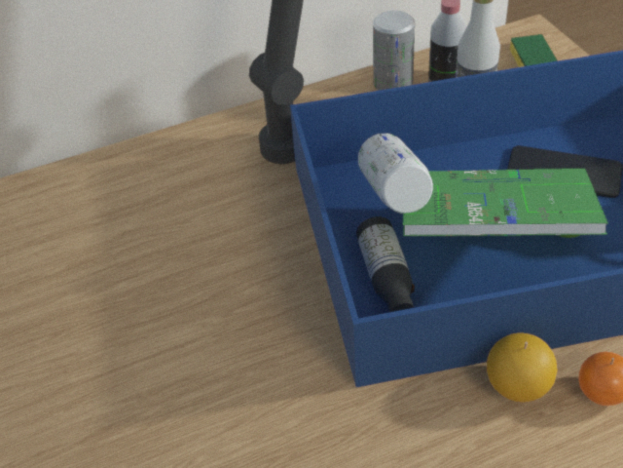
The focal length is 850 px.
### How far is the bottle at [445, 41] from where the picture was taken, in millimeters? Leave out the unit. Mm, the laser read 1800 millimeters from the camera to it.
1800

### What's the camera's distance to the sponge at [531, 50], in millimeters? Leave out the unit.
1933

